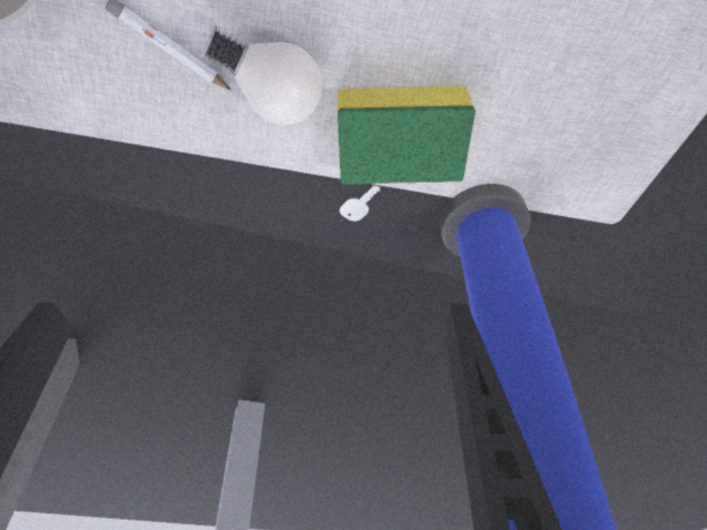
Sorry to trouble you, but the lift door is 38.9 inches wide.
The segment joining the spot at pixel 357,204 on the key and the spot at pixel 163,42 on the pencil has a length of 8.7 inches.
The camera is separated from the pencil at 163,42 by 14.3 inches.
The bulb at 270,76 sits 13.4 inches from the camera.
